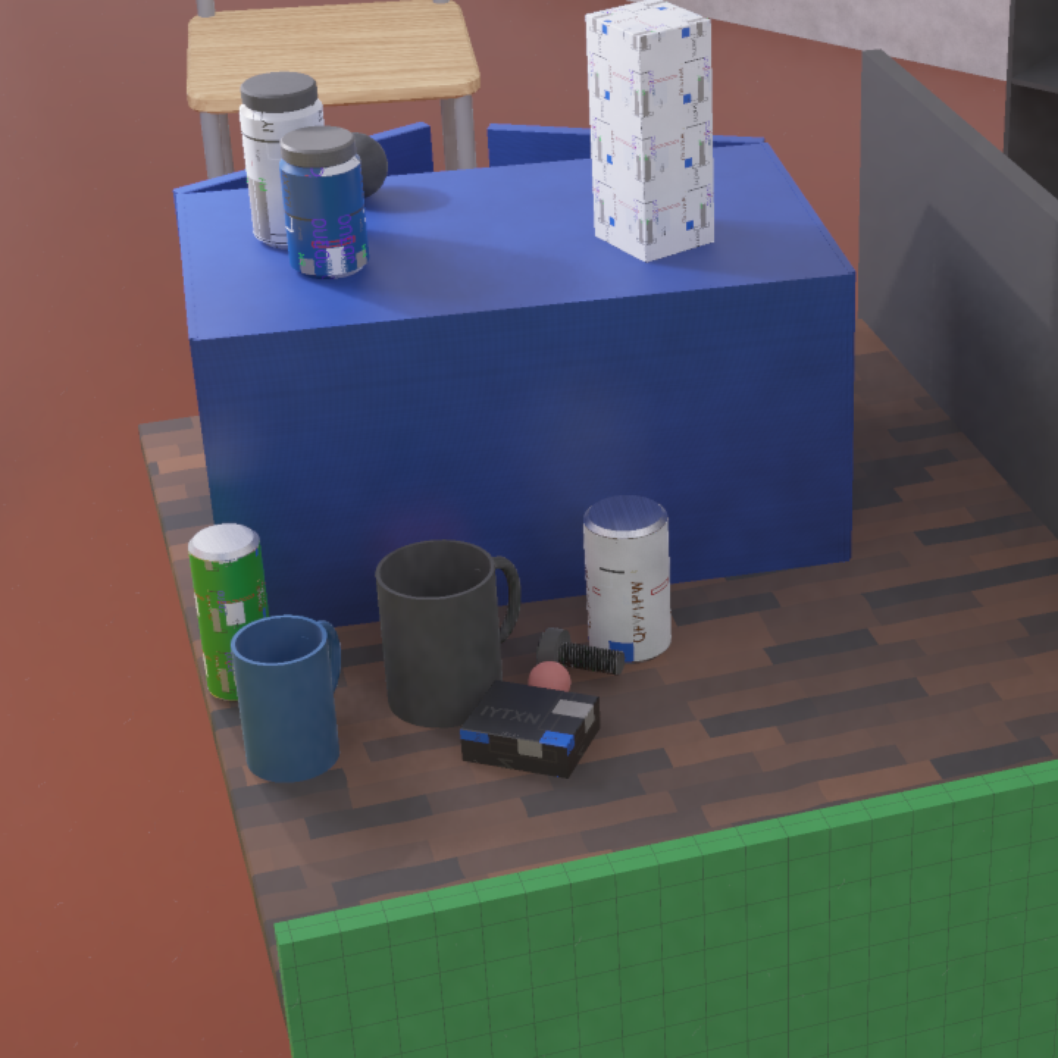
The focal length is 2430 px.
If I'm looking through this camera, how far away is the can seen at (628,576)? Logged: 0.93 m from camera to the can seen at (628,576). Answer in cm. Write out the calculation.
Depth: about 93.0 cm (from the question)
So the depth is 93.0 cm.
